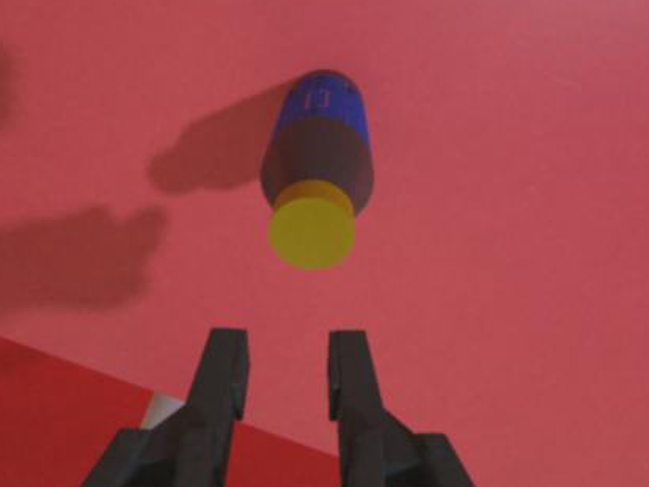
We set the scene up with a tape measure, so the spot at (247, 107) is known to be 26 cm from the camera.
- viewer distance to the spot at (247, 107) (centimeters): 26
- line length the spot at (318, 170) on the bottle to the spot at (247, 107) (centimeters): 12.4
